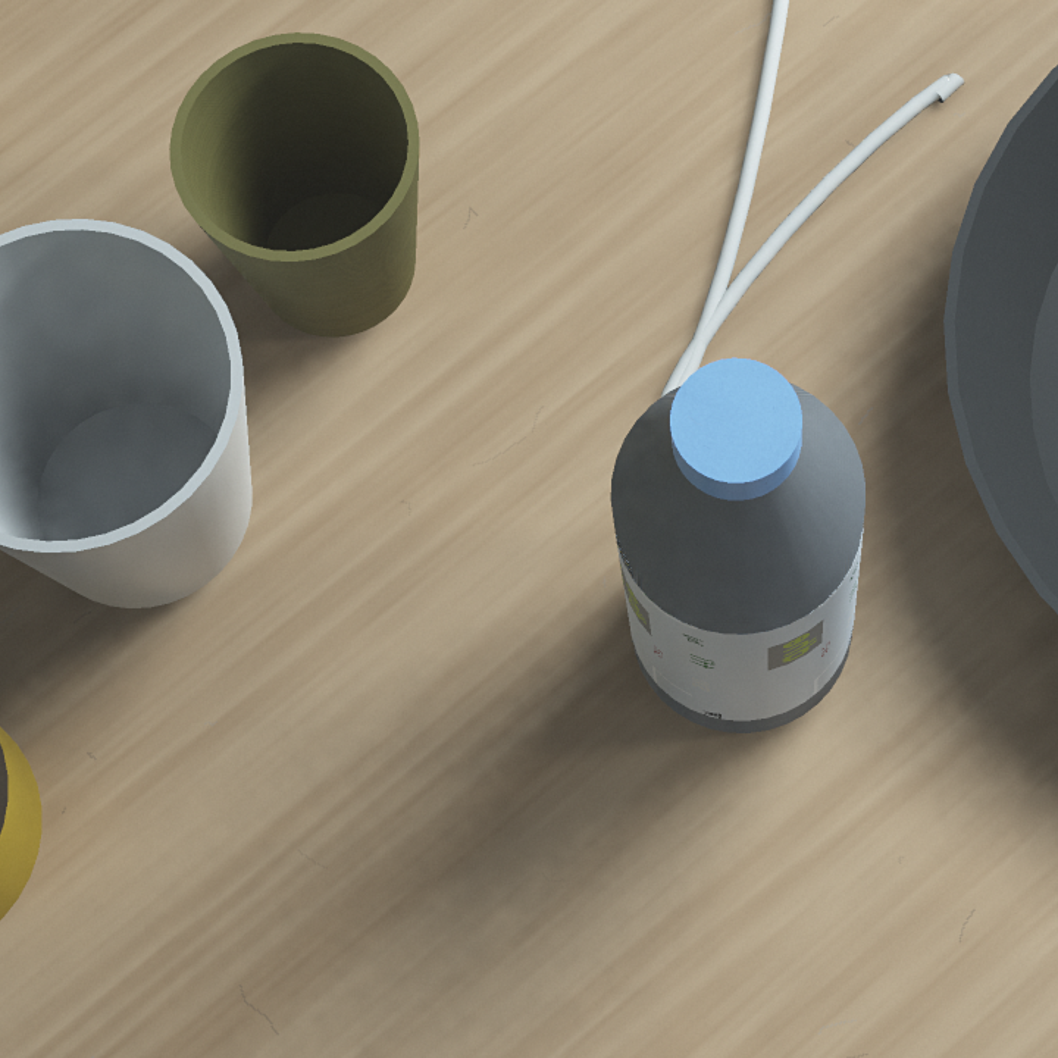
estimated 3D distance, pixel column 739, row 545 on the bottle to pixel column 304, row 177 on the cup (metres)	0.234
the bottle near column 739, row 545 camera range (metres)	0.718
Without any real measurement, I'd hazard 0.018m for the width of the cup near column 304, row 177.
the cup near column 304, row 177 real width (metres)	0.086
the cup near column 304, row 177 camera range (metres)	0.883
